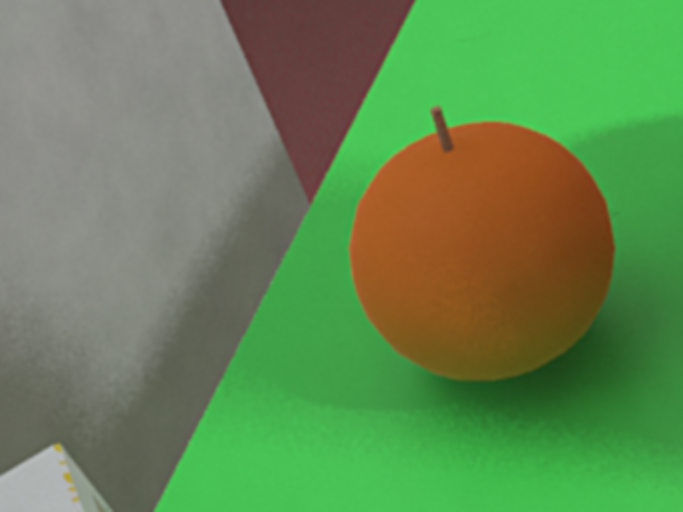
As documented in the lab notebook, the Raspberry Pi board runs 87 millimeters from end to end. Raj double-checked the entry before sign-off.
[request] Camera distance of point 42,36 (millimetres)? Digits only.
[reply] 577
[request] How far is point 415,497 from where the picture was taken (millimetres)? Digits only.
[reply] 208
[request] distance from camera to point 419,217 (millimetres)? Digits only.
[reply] 199
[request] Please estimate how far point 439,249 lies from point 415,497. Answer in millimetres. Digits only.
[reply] 56
